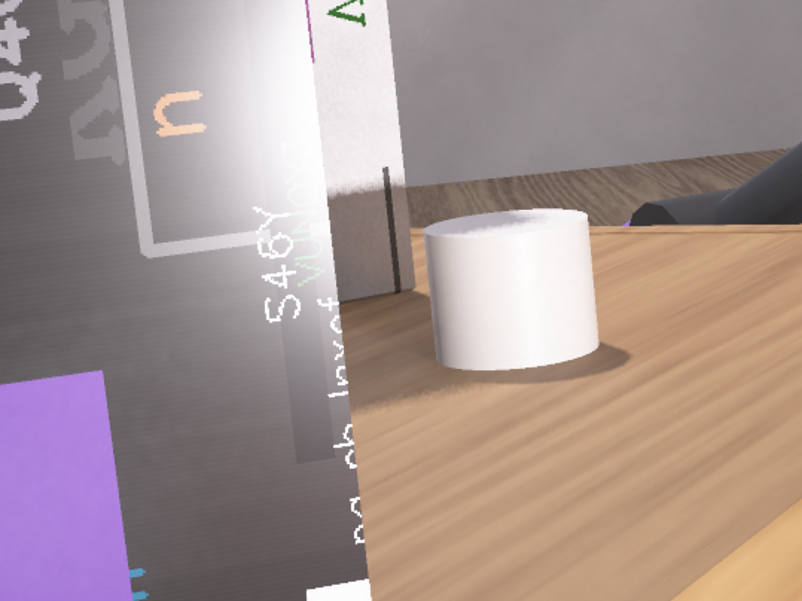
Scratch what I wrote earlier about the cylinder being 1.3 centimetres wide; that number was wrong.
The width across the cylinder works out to 2.8 centimetres.
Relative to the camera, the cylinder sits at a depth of 37.2 centimetres.
